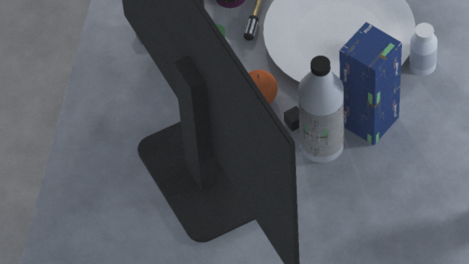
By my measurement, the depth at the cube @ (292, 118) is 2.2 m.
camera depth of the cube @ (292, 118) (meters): 2.2
